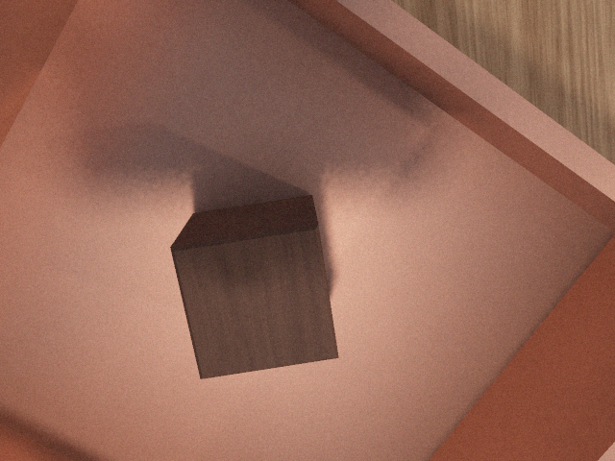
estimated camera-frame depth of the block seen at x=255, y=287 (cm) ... 18.4
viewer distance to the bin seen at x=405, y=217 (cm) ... 23
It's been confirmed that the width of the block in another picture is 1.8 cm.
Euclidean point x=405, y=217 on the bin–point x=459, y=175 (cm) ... 2.7
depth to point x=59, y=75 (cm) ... 21
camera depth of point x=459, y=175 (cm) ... 22.6
